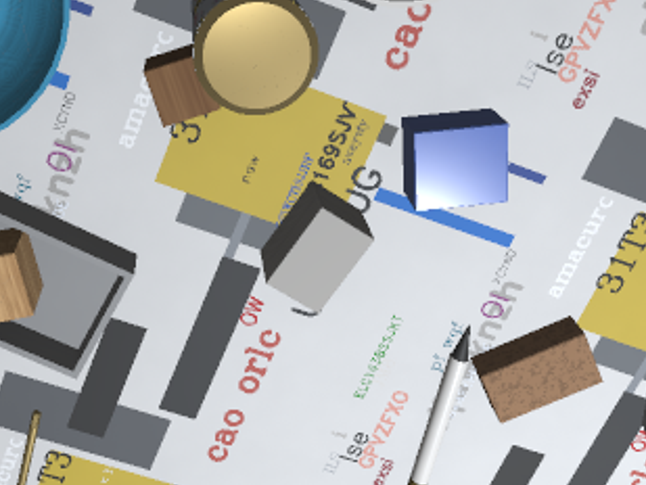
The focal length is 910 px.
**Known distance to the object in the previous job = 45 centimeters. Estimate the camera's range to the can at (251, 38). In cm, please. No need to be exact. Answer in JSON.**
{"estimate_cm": 37}

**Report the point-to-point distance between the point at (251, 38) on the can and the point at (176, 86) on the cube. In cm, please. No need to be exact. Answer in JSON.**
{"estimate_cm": 12}

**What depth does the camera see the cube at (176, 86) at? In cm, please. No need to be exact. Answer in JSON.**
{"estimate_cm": 48}

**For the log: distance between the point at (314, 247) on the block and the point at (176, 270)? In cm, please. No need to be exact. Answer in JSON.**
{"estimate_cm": 10}

